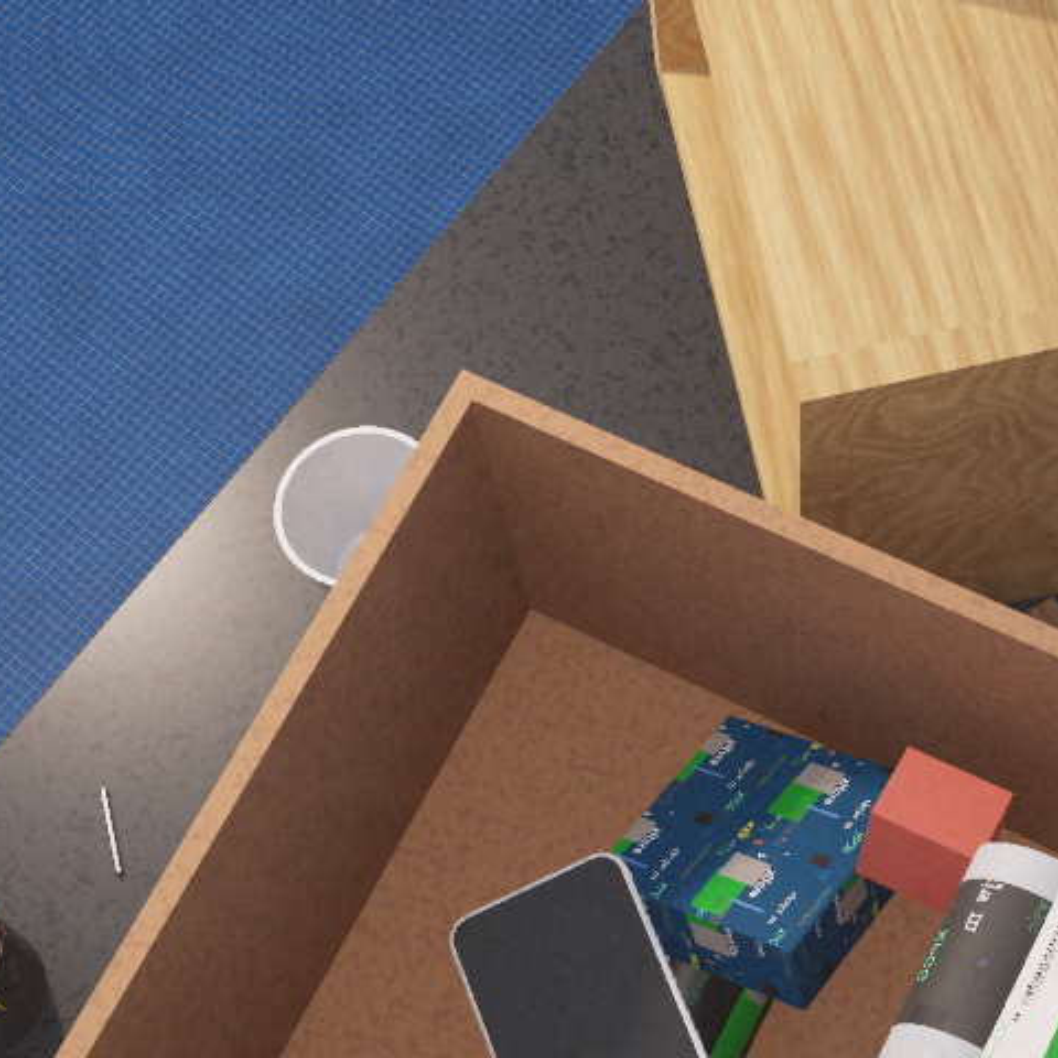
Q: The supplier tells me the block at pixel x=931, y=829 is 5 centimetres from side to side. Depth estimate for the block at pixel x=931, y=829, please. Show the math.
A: True size = 5.0 cm (given)
Edge pixels: (876, 806), (974, 852)
Apparent size = √((974 - 876)² + (852 - 806)²) = 108 px
Focal length ≈ 2390 px
Distance = focal length · true size / apparent size = 2390 · 5.0 / 108 = 110.6 cm
